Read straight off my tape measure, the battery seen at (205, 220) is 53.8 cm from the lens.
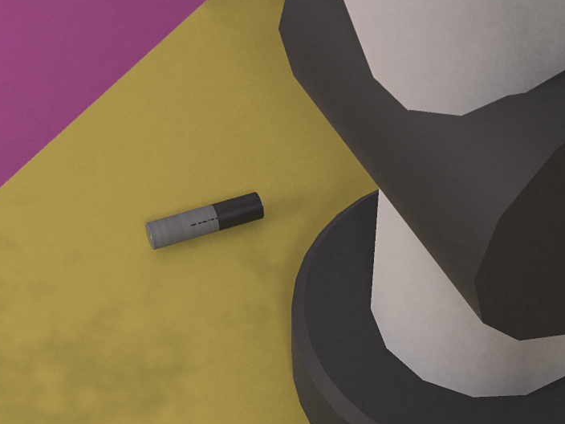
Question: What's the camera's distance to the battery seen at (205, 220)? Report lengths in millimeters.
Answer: 538 mm

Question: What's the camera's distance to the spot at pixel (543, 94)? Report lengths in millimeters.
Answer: ~344 mm

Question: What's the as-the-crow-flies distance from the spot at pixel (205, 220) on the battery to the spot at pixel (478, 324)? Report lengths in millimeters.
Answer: ~143 mm

